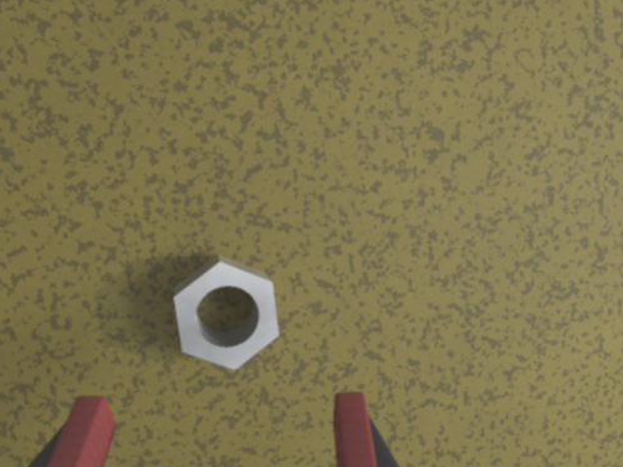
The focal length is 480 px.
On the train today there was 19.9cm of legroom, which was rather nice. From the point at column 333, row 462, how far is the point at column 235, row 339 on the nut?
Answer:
7cm.
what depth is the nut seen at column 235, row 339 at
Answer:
16.2cm.
